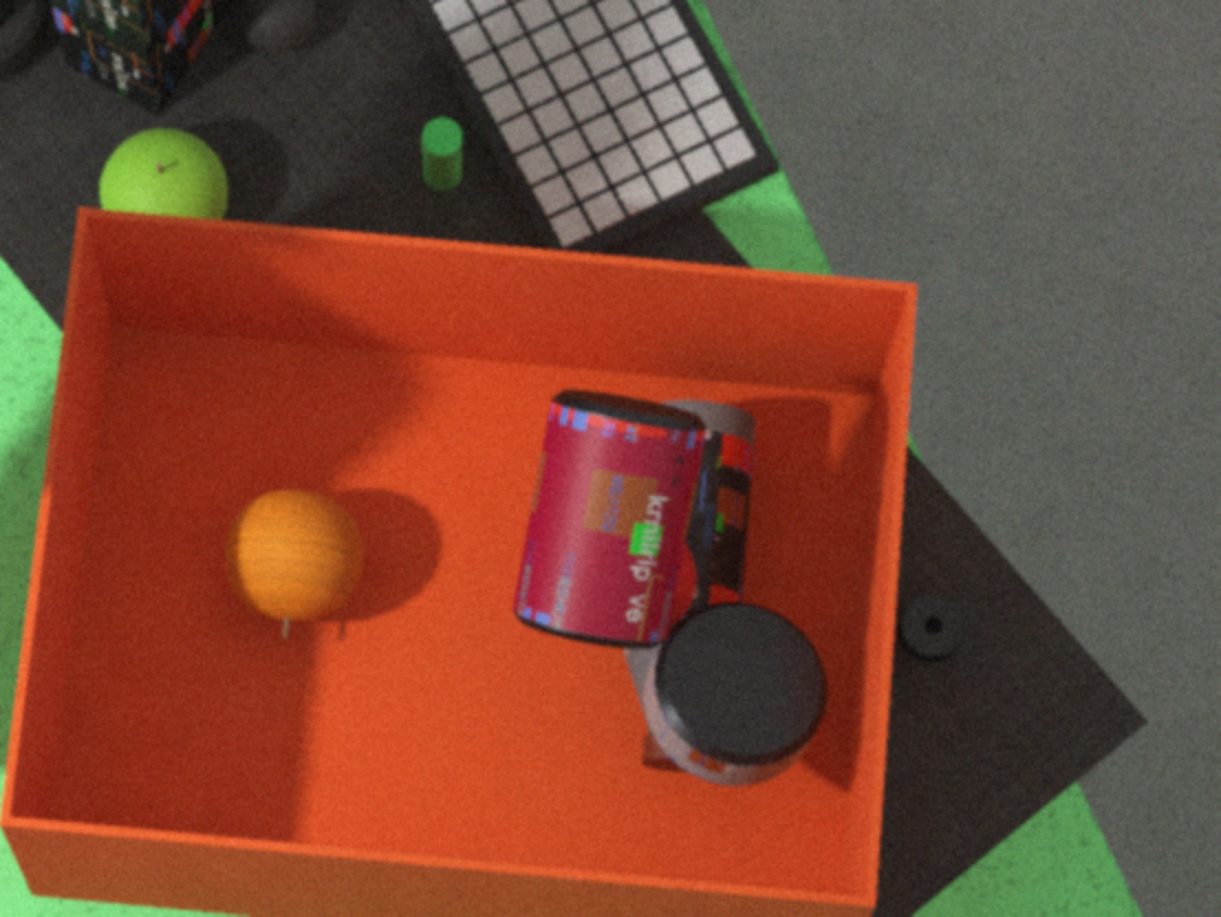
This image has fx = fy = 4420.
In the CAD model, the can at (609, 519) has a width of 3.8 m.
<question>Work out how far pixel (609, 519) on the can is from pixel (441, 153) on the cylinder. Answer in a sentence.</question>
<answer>They're about 0.28 m apart.</answer>
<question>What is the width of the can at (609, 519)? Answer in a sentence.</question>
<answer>That 3.8 m doesn't fit this picture. I'd estimate 0.07 m.</answer>
